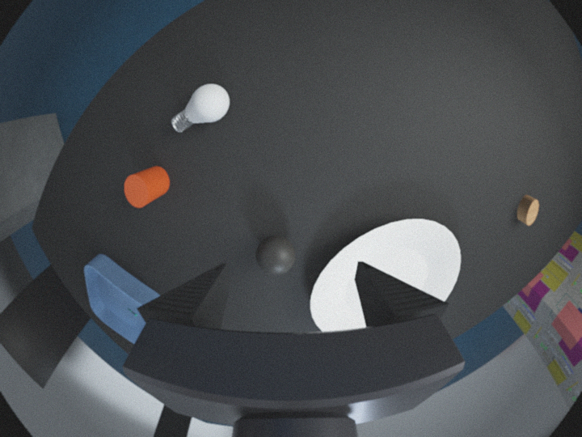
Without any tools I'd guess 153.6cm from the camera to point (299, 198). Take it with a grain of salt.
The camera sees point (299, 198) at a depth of 20.5cm.
